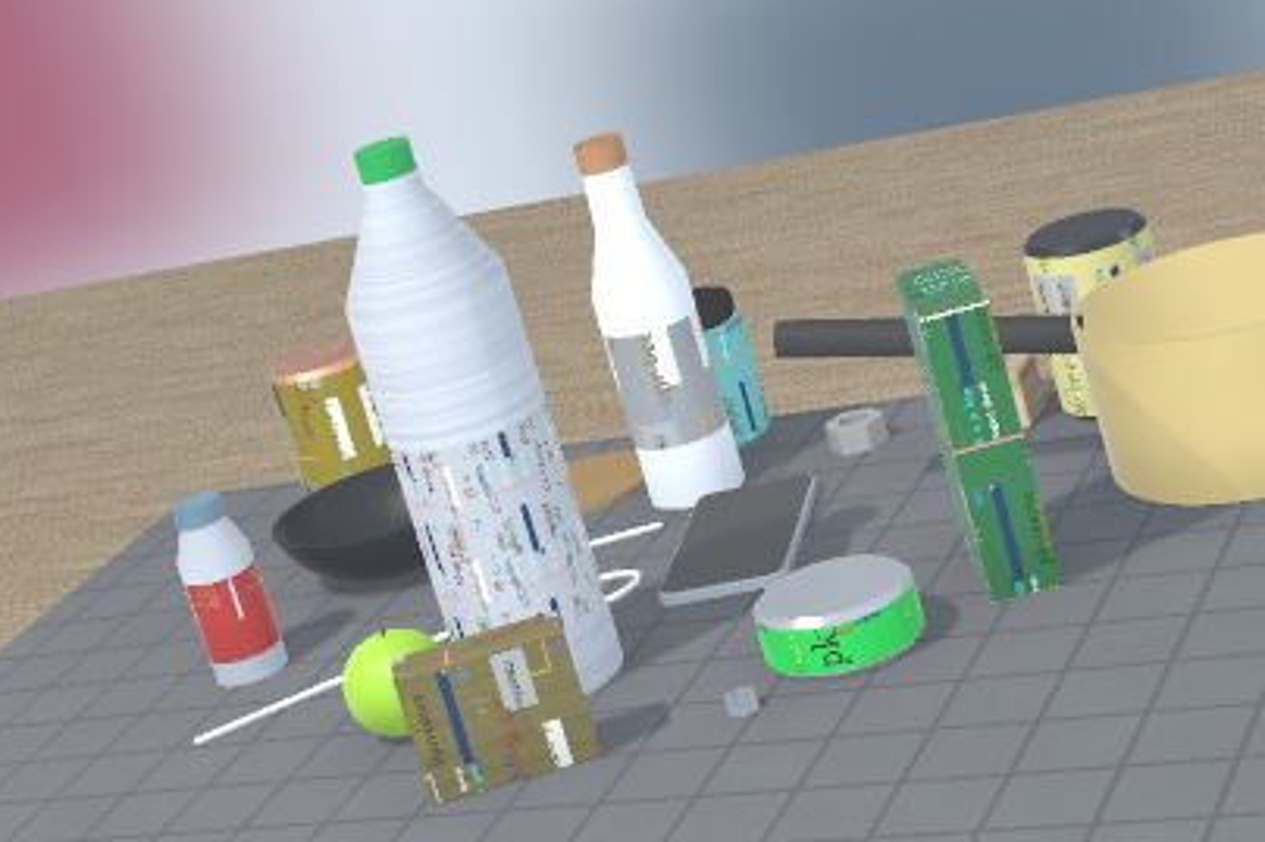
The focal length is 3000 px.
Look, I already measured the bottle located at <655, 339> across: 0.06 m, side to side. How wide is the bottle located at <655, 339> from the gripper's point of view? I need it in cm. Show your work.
Actual size ~ 6.0 cm (as stated)
So the width is 6.0 cm.
